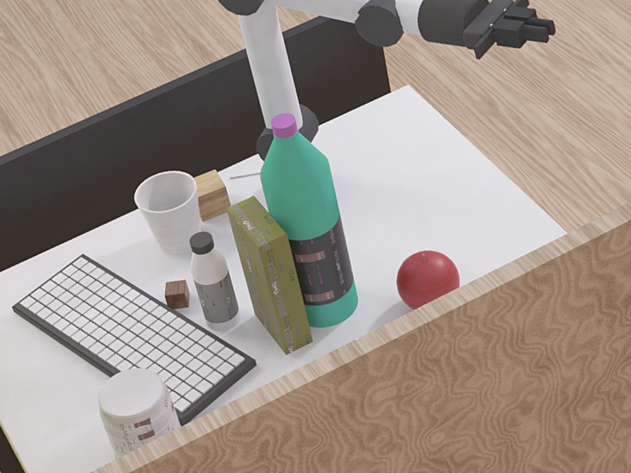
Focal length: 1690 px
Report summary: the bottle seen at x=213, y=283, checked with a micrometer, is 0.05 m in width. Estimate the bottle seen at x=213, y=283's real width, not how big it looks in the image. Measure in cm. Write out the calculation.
Real size = 5.0 cm, as given
No estimate is needed, so the answer is 5.0 cm.
